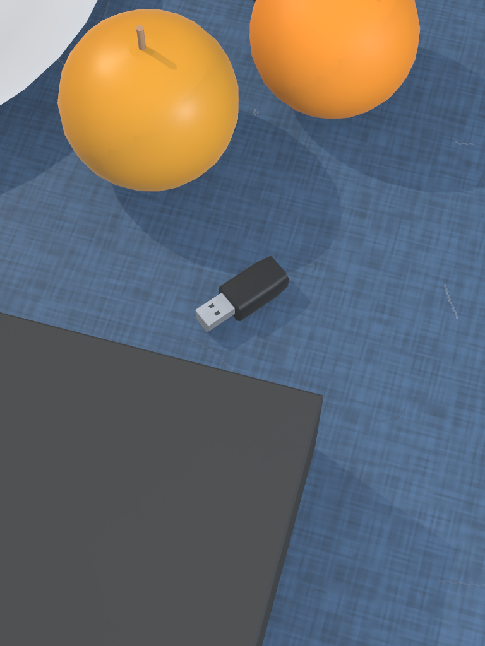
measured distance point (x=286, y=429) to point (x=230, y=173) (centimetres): 13.4
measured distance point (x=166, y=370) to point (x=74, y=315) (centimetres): 7.6
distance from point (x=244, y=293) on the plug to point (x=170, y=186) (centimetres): 4.9
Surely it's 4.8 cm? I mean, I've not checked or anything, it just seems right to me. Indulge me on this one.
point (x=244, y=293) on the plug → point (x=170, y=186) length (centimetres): 4.9
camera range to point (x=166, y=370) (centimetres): 35.5
